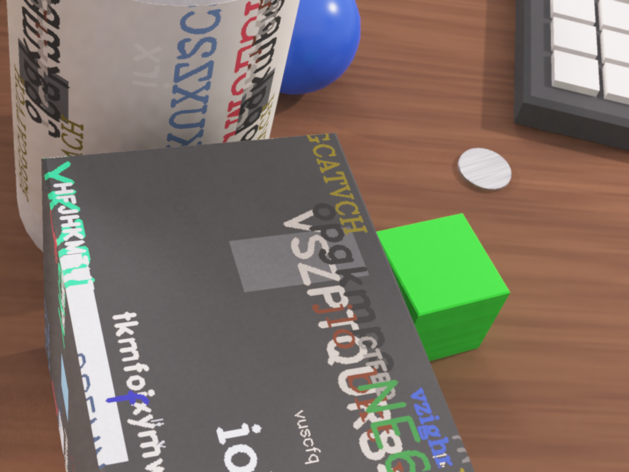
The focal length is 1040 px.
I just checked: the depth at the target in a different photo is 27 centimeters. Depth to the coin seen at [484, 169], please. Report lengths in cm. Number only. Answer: 34.6
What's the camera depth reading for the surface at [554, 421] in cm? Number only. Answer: 29.1
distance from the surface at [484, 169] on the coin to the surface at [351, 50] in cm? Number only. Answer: 6
